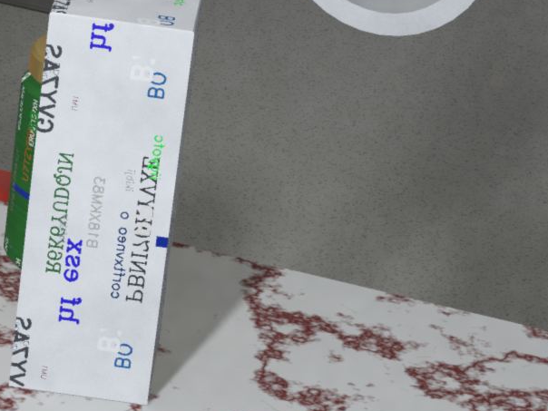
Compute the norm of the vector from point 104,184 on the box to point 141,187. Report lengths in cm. 2 centimeters
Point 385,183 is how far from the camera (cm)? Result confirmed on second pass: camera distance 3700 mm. 370 centimeters
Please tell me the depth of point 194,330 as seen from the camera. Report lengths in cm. 168 centimeters
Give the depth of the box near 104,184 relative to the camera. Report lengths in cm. 155 centimeters
